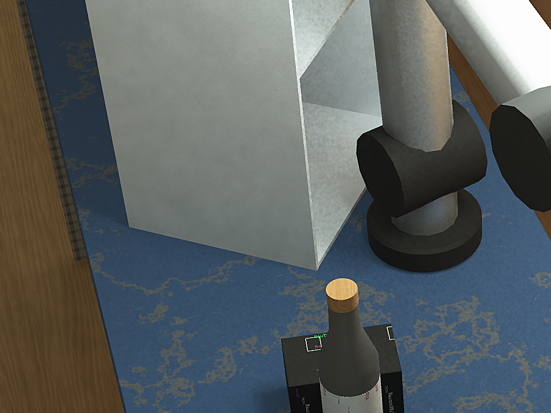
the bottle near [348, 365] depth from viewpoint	1.66 m.
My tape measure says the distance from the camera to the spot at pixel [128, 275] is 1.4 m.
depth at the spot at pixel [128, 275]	1.4 m.
